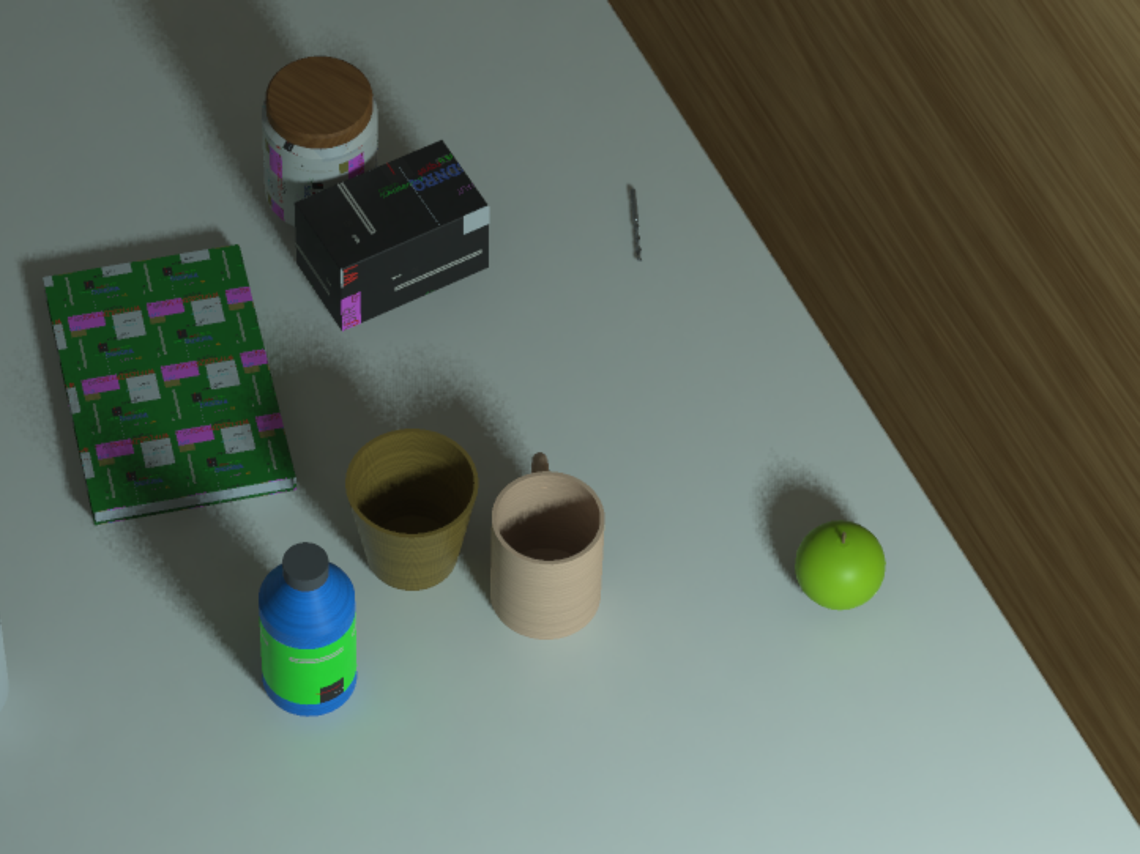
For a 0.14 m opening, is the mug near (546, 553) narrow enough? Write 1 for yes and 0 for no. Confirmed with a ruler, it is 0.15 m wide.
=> 0
